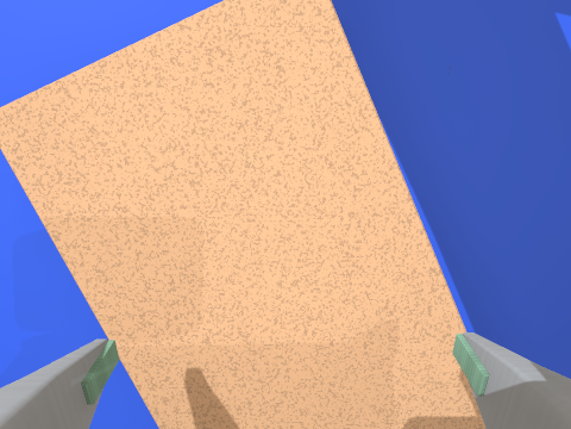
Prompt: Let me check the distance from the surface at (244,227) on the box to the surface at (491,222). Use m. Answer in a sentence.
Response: My estimate is 0.118 m.

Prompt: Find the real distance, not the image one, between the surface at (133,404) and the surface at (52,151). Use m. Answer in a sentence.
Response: I get 0.127 m.

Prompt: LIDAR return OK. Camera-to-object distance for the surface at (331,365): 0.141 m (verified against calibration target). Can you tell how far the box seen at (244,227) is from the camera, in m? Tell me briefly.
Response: Depth: 0.134 m.

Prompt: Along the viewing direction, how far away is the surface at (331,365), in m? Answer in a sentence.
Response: It's 0.141 m away.

